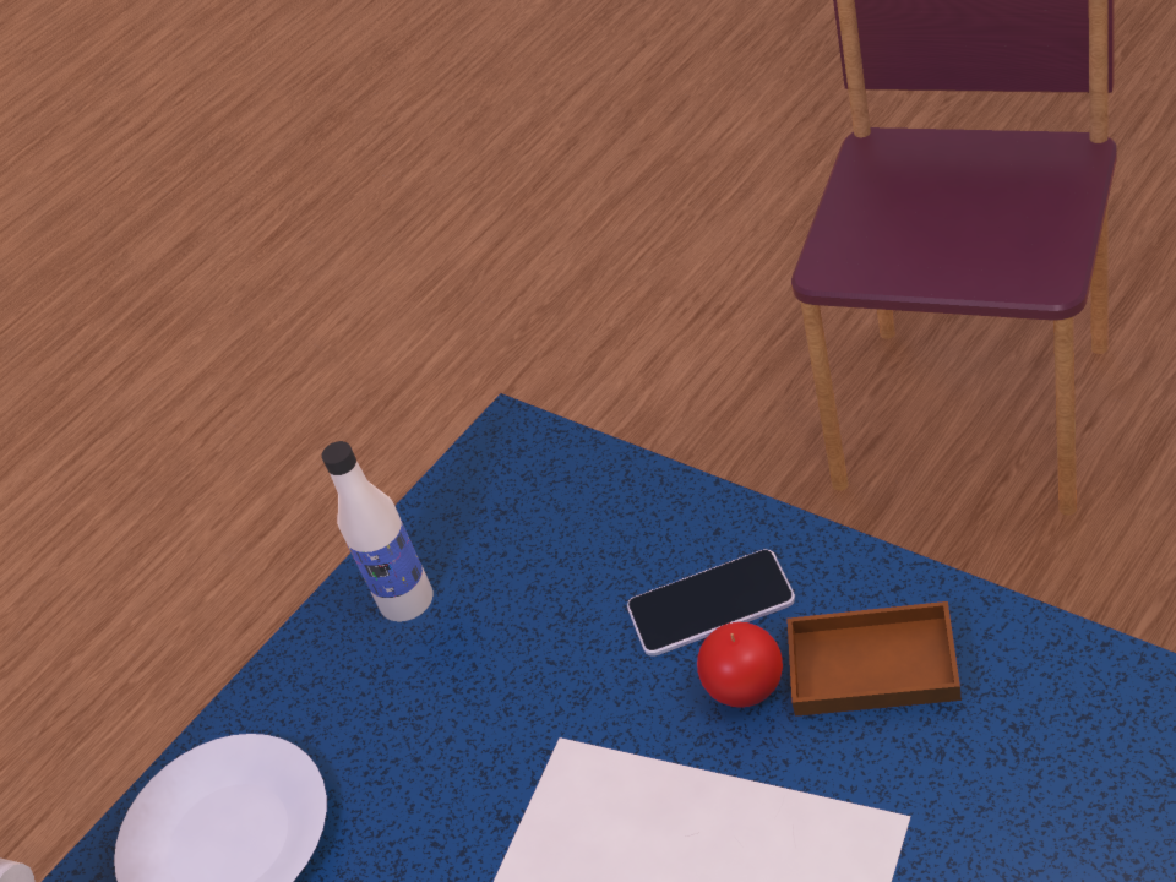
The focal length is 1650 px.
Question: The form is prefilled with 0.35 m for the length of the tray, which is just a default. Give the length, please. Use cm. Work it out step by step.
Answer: Depth ≈ 158.0 cm
Opposite edges: (790, 668), (955, 650)
Span in pixels = sqrt((955 - 790)^2 + (668 - 650)^2) = 166 px
Actual span = depth * span in pixels / focal length = 158.0 * 166 / 1650 = 15.9 cm
